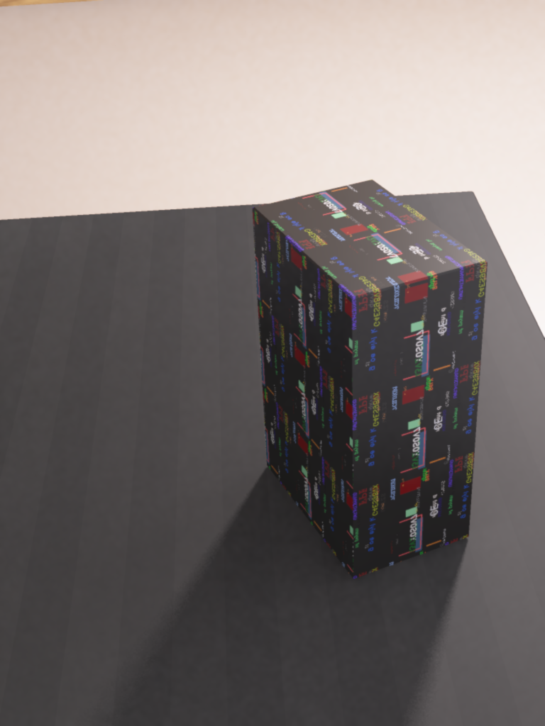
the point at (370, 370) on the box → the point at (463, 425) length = 7 cm
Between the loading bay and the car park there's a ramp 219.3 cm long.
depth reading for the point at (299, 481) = 59.3 cm
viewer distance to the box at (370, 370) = 49.5 cm
